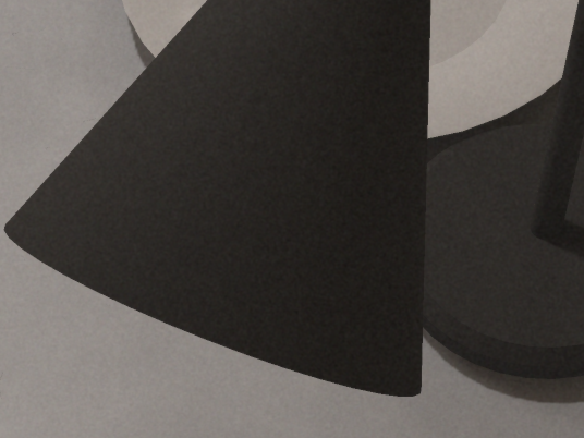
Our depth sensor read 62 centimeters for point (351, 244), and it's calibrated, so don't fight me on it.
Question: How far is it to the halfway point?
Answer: 31 centimeters

